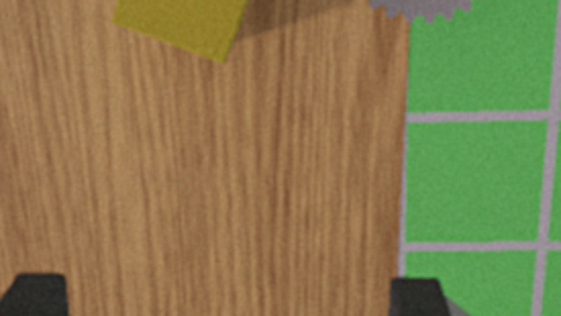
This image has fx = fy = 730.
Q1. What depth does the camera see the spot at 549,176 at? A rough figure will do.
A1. 9 inches

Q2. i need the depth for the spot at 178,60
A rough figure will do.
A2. 9 inches

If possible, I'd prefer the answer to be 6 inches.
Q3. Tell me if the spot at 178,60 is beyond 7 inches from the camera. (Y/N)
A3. Y

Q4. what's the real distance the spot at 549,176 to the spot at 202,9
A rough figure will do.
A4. 5 inches

